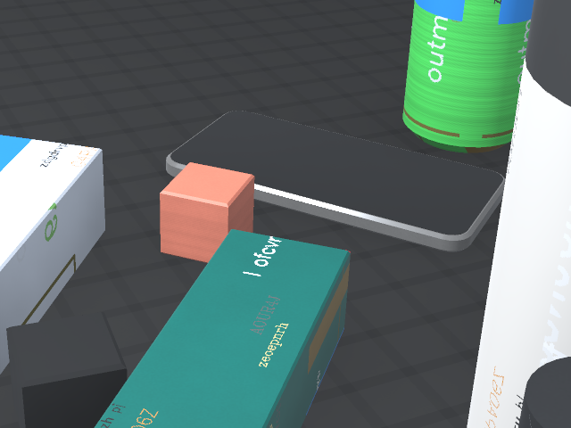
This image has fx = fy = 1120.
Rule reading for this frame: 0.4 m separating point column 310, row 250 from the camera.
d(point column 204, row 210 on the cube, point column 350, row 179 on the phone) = 0.09 m.
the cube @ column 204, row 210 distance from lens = 0.443 m.
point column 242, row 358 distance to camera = 0.342 m.
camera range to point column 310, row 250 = 0.4 m.
